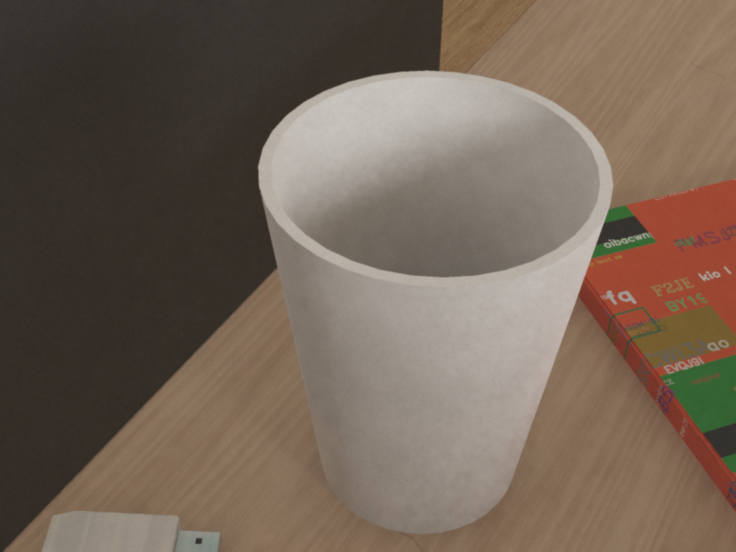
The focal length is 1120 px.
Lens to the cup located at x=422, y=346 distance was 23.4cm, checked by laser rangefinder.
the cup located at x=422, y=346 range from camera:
23.4cm
